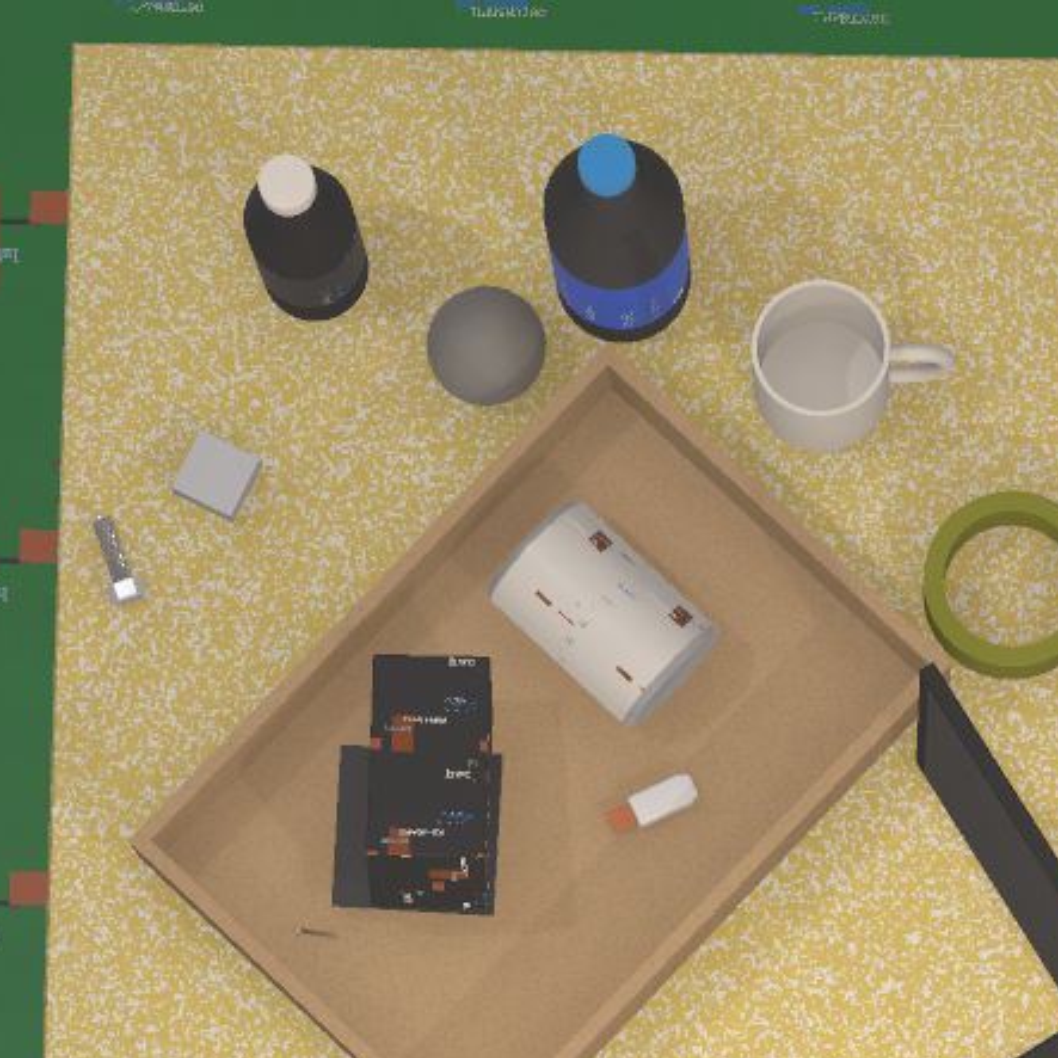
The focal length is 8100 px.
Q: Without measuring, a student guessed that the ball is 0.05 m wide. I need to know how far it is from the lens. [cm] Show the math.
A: Actual size ≈ 6.5 cm
Edges: (428, 346), (545, 346)
Size in pixels = 545 − 428 = 117 px
Distance from the camera = focal length × actual size ÷ size in pixels = 8100 × 6.5 ÷ 117 = 450.0 cm
